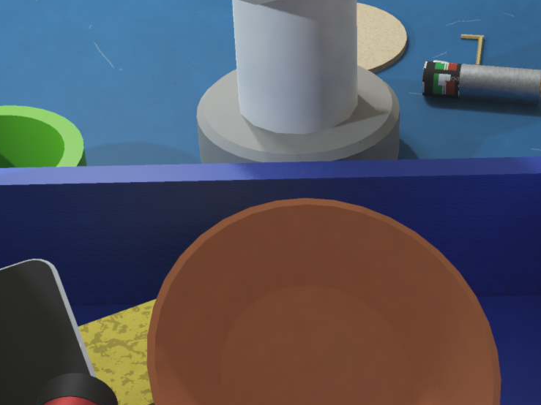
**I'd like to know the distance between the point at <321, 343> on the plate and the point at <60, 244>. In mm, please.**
154

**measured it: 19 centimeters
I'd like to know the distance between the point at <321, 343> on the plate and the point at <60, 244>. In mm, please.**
190

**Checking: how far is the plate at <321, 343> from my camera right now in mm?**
657

